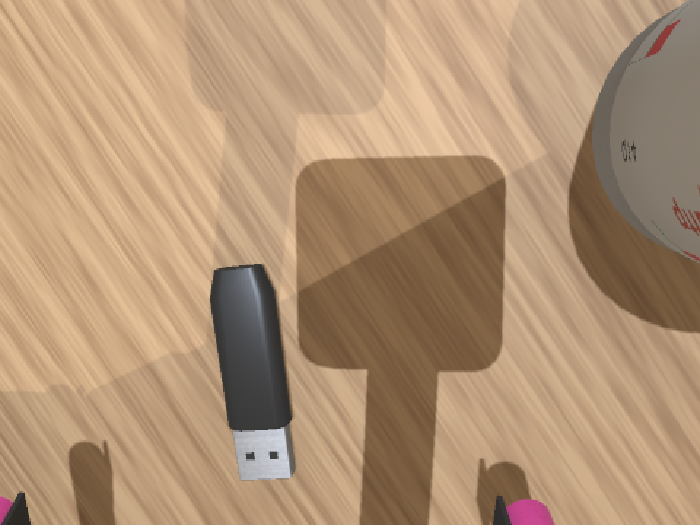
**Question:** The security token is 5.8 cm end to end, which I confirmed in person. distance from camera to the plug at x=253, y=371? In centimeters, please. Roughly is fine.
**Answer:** About 15 cm from the camera.

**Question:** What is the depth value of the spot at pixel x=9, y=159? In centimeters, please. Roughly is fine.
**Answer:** Depth: 16 cm.

